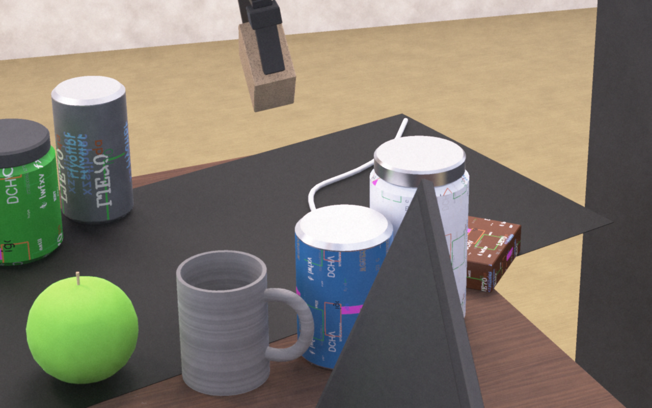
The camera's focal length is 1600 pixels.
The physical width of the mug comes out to 3.9 inches.
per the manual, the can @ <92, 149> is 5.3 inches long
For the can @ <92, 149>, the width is 2.6 inches.
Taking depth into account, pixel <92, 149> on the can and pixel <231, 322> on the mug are 12.7 inches apart.
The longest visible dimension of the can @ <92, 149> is 5.3 inches.
